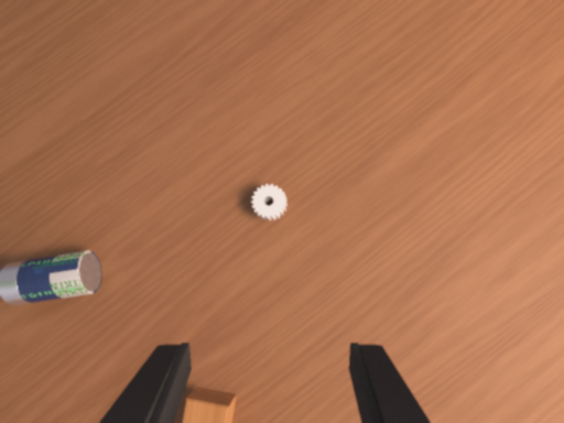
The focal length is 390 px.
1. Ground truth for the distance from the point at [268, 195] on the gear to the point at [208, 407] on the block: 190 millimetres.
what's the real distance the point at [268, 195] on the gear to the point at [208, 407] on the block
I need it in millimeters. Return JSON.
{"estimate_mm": 190}
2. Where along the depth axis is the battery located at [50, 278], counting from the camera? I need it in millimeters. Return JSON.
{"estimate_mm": 347}
